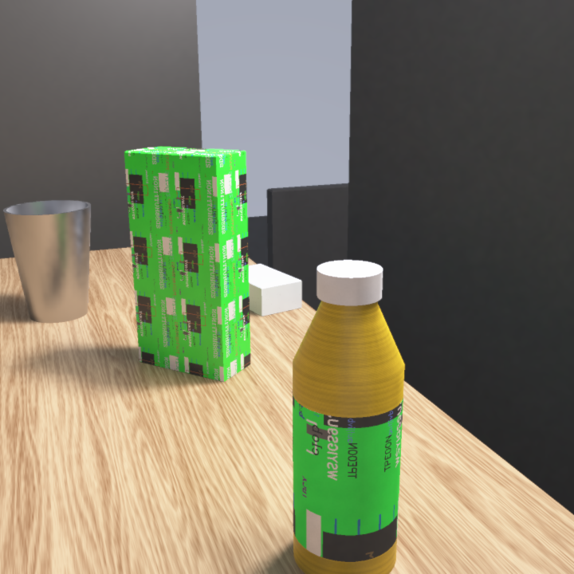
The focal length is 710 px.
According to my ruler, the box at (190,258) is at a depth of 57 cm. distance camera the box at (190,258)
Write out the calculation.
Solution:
Distance from the camera = 57.0 cm, as given
No estimate is needed, so the answer is 57.0 cm.
